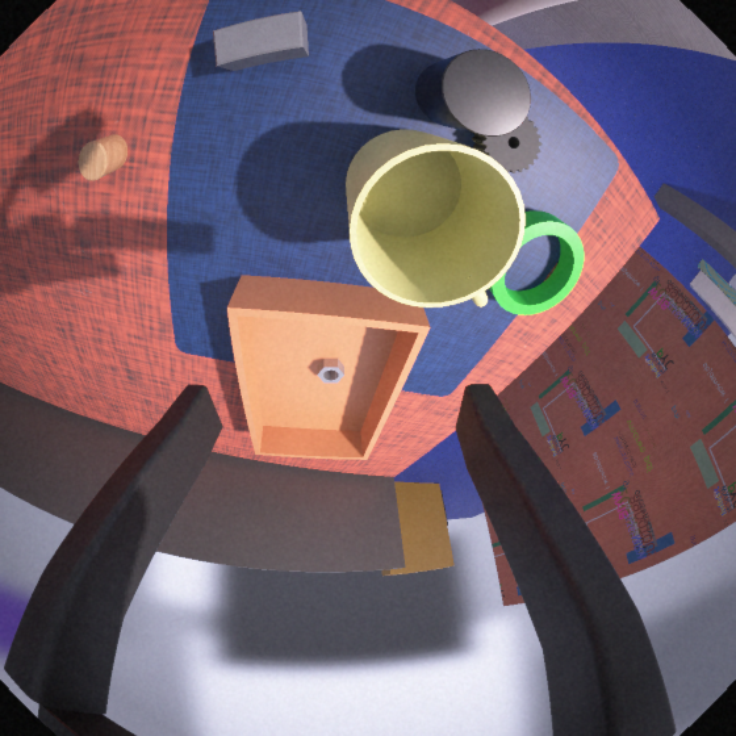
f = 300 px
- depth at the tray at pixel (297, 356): 31.3 cm.
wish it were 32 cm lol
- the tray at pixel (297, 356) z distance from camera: 31.3 cm.
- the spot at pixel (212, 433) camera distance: 10 cm.
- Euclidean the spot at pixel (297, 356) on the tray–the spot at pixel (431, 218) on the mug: 19.3 cm.
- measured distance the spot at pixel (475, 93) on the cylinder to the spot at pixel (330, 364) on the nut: 26.9 cm.
